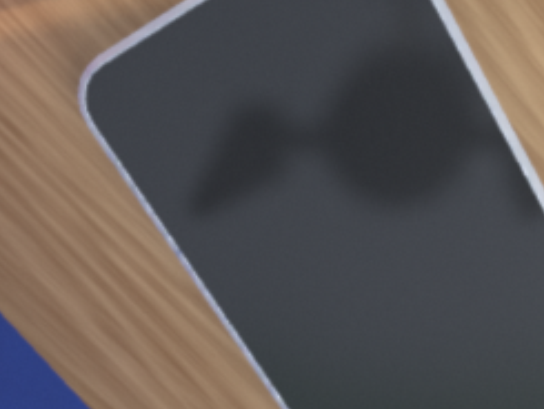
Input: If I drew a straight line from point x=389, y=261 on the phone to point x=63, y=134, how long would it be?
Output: roughly 7.4 cm
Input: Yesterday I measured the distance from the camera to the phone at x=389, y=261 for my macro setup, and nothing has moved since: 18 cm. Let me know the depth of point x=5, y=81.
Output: roughly 19.1 cm
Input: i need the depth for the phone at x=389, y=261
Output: 18 cm
